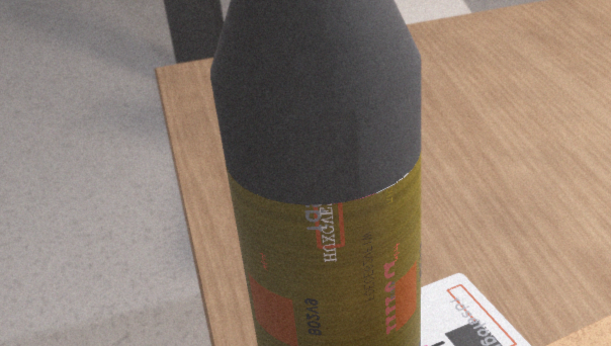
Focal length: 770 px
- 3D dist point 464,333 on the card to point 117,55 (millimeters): 2419
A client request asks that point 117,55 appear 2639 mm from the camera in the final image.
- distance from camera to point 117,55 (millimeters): 2670
